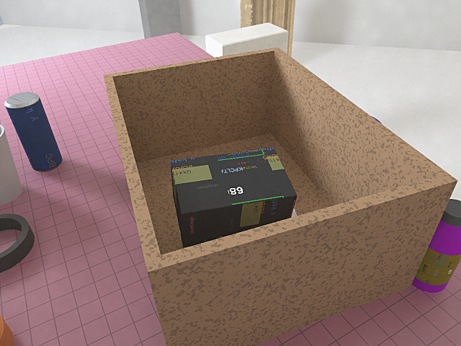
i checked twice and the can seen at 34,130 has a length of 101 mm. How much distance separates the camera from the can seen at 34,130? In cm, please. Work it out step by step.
Physical size ≈ 10.1 cm (given)
Edges: (18, 93), (52, 170)
Size in pixels = √((52 - 18)² + (170 - 93)²) = 84 px
Focal length ≈ 370 px
Depth = focal length × physical size / size in pixels = 370 × 10.1 / 84 = 44.5 cm
